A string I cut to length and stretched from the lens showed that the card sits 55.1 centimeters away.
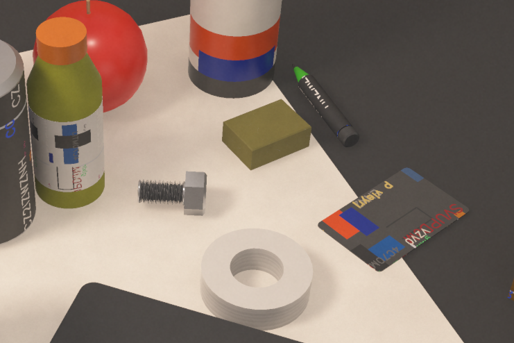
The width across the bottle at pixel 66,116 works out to 3.3 centimeters.
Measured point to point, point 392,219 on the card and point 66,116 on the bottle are 16.1 centimeters apart.
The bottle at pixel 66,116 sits 52.1 centimeters from the camera.
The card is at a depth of 55.1 centimeters.
